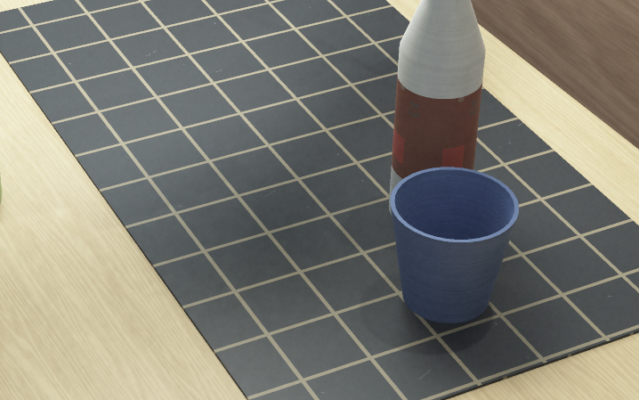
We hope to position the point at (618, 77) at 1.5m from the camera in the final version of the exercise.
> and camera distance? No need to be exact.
The depth is 1.81m.
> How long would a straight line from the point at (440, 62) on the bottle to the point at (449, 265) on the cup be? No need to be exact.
That's roughly 0.14m.
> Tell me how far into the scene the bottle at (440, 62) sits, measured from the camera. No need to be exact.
Somewhere near 1.13m.
